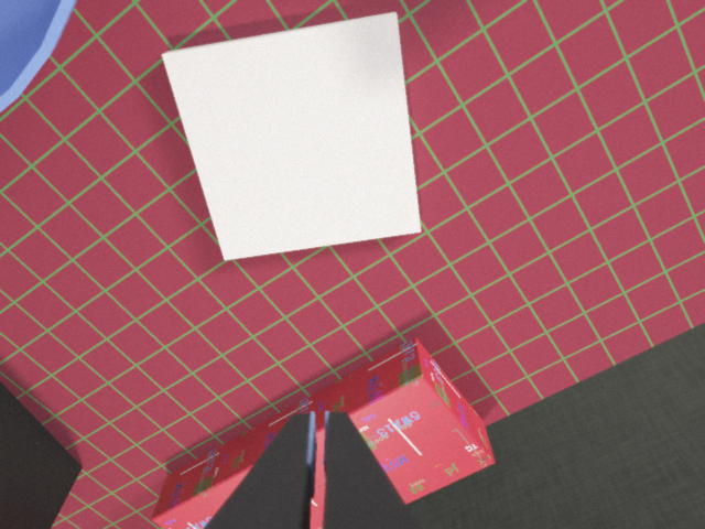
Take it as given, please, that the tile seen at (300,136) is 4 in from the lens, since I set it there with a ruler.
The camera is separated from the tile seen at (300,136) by 4 in.
